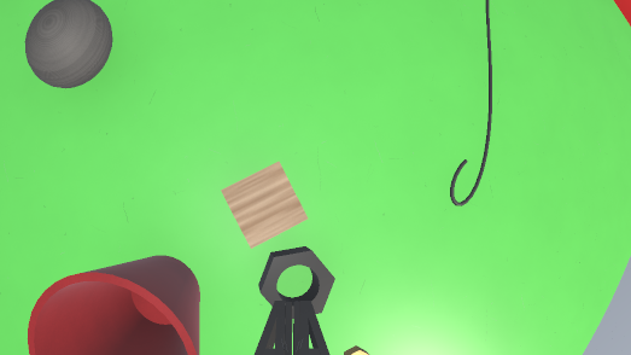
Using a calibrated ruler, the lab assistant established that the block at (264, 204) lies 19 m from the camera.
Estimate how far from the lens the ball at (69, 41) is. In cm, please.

It's about 15.2 cm away.

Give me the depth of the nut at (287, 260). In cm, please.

The nut at (287, 260) sits about 20.1 cm away.

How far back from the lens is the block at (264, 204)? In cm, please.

About 18.7 cm, going by the photo. Is 19 m a typo?

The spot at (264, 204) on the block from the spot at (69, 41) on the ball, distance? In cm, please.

Approximately 14 cm.

